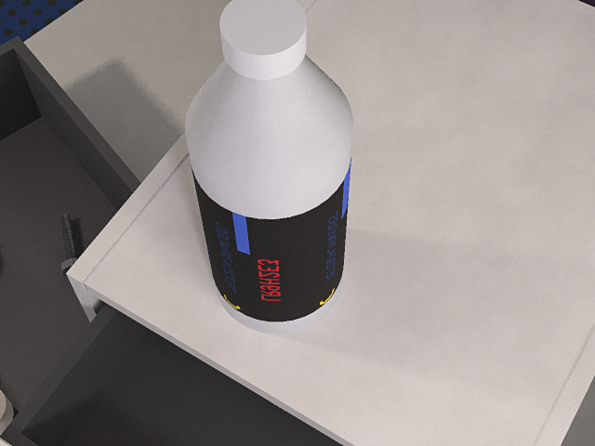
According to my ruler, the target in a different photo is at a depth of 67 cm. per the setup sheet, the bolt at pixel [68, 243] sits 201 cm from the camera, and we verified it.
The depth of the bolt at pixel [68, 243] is 201 cm.
